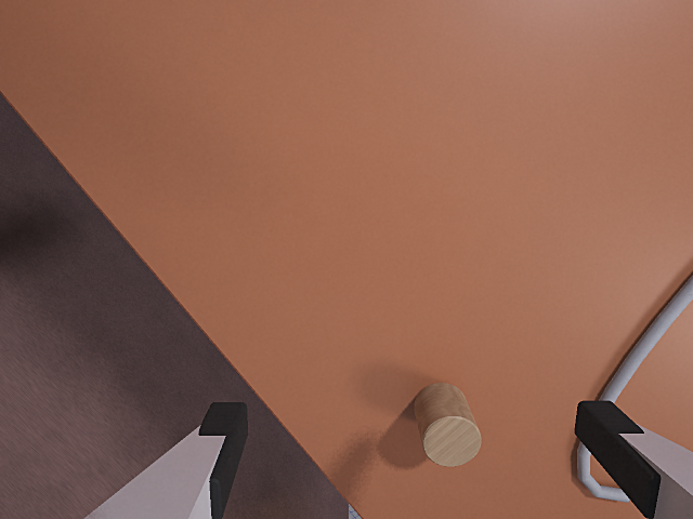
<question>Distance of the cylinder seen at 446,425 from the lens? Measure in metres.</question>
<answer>0.229</answer>
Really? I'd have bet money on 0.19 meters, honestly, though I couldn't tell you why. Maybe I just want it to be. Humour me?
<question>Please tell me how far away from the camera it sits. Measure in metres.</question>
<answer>0.229</answer>
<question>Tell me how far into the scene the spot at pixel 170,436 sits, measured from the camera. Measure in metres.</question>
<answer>0.598</answer>
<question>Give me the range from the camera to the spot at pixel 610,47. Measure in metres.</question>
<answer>0.213</answer>
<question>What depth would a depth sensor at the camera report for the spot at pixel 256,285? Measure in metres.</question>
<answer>0.245</answer>
